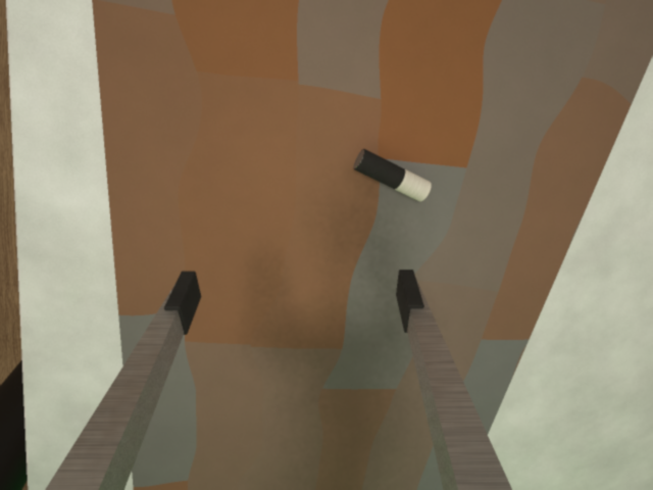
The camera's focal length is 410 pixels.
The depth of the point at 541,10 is 23 centimetres.
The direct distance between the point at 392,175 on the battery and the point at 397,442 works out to 26 centimetres.
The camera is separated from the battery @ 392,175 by 25 centimetres.
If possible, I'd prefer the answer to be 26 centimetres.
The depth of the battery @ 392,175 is 25 centimetres.
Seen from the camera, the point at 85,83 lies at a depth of 23 centimetres.
